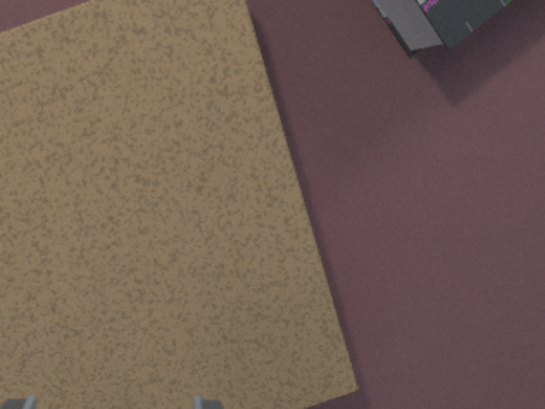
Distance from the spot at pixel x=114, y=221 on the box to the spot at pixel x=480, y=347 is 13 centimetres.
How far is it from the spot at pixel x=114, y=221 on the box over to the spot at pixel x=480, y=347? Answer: According to the information above, 13 centimetres.
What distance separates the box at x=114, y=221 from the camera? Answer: 14 centimetres from the camera.
